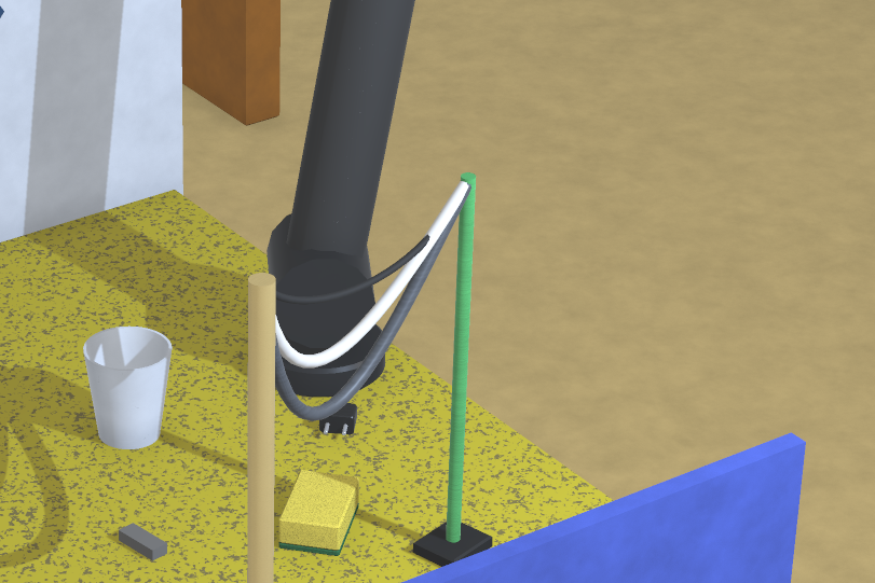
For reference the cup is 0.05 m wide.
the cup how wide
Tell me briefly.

Using the given value, 0.05 m.

